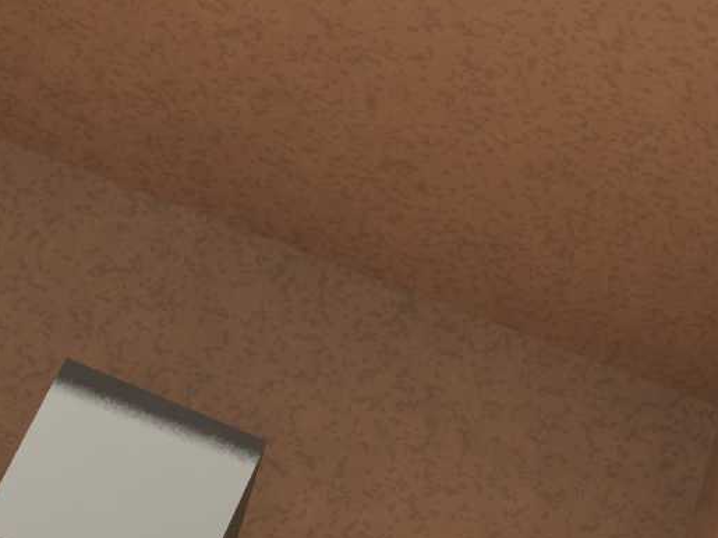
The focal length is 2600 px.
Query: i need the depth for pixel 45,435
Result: 551 millimetres.
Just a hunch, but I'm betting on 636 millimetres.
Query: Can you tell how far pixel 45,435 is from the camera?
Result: 551 millimetres.
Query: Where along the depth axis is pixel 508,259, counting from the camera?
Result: 625 millimetres.
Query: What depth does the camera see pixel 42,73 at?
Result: 624 millimetres.
